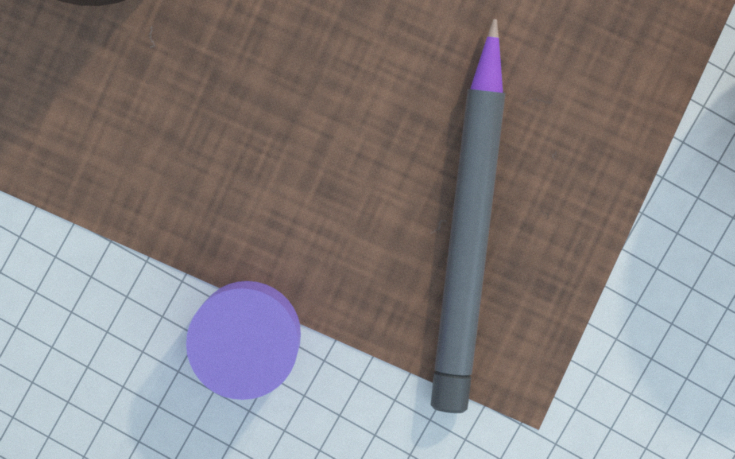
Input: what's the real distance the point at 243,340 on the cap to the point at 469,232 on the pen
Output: It's about 70 millimeters.
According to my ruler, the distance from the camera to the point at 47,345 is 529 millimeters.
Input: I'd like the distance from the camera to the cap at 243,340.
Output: Depth: 507 millimeters.
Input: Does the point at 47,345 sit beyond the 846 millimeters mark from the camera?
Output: Nope
